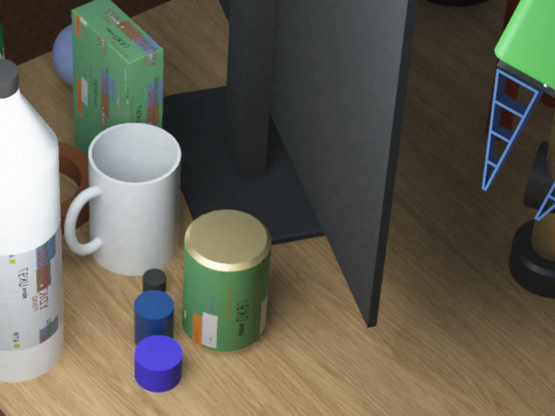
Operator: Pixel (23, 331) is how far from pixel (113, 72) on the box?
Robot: About 0.26 metres
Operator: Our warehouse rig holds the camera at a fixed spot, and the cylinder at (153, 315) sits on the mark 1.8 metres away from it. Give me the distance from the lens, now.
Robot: 1.8 metres
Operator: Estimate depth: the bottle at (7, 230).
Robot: About 1.66 metres
